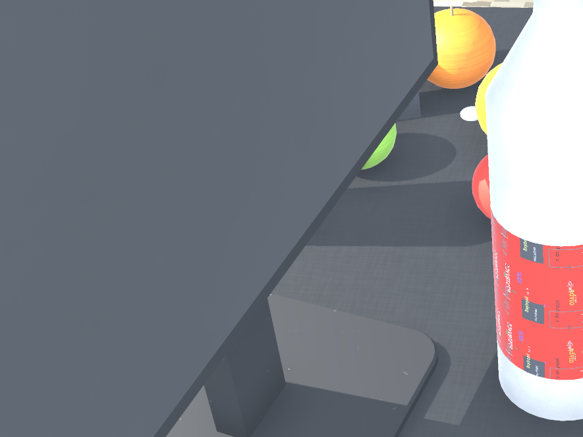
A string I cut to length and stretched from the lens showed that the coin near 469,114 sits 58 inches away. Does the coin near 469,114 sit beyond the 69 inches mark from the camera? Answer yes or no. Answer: no
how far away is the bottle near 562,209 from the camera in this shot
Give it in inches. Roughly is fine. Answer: 36
